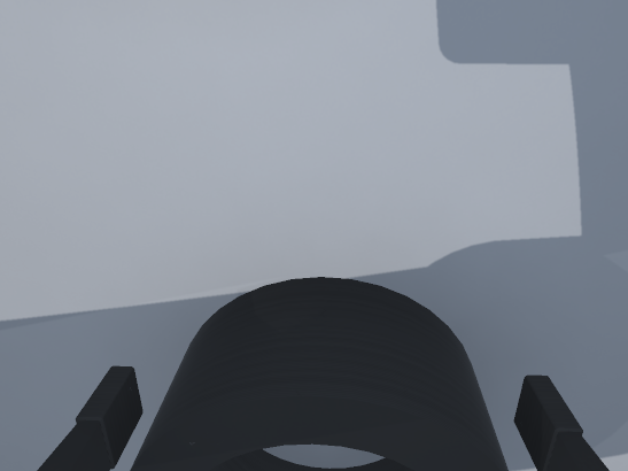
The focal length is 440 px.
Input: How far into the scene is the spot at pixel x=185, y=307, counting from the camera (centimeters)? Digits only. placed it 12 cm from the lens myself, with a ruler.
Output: 12
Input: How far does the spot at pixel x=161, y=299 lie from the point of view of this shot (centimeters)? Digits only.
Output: 11.9
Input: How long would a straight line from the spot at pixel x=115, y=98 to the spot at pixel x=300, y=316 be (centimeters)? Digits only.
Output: 6.1
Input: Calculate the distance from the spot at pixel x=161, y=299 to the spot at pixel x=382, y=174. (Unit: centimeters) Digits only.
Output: 6.7
